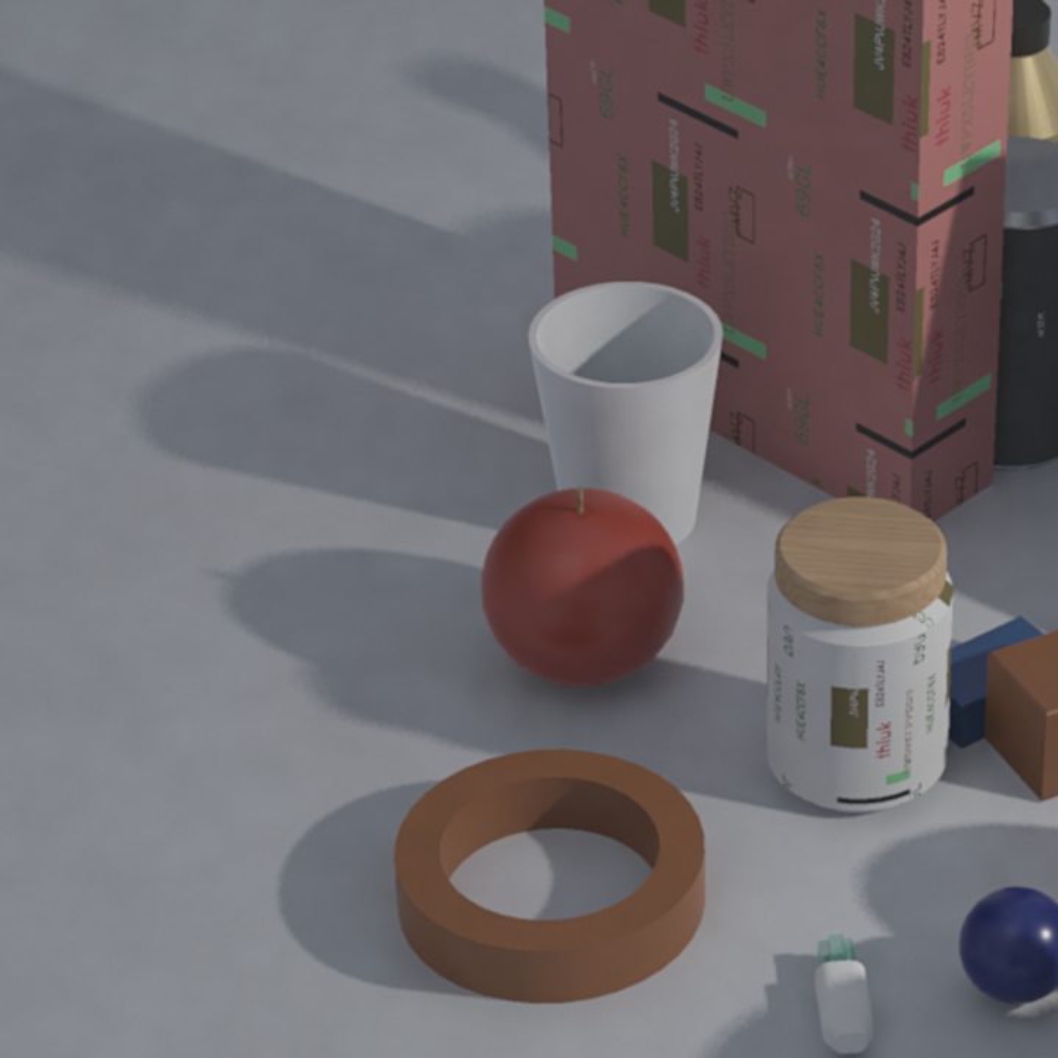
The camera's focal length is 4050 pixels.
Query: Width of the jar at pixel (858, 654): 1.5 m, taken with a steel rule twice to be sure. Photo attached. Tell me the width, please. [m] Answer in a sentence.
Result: I think there's been a mix-up: it looks like 0.06 m, not 1.5 m.
